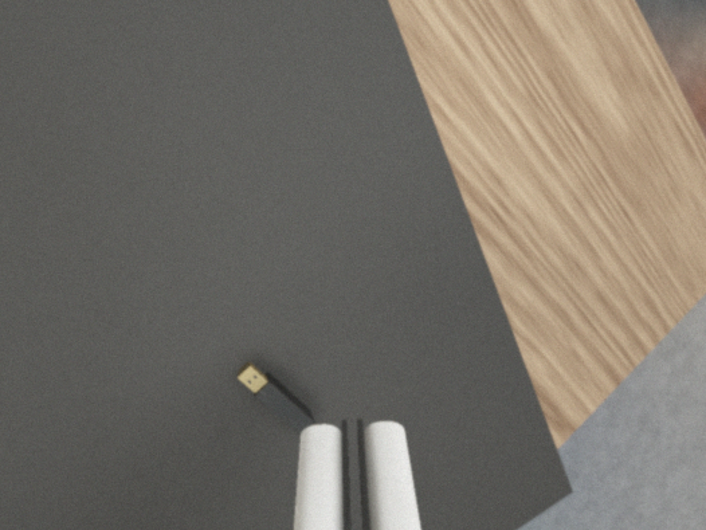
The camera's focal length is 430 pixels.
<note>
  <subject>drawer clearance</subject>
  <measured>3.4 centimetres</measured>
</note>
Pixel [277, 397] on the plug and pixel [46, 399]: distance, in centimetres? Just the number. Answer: 10.1
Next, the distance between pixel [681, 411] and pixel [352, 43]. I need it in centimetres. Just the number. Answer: 178.5
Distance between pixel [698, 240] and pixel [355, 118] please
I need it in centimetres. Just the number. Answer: 23.6
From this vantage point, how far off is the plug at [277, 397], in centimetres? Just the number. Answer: 20.8
